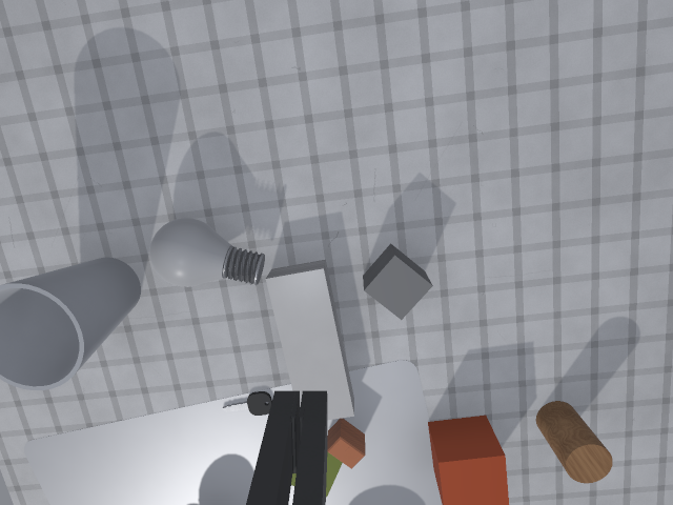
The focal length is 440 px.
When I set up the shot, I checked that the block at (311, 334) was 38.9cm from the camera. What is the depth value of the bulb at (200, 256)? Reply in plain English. Relative to the camera, the bulb at (200, 256) sits at a depth of 35.2cm.
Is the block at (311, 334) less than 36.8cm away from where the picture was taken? no
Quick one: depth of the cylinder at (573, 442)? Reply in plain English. The camera sees the cylinder at (573, 442) at a depth of 37.7cm.
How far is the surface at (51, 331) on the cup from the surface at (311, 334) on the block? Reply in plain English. The distance from the surface at (51, 331) on the cup to the surface at (311, 334) on the block is 21.6cm.
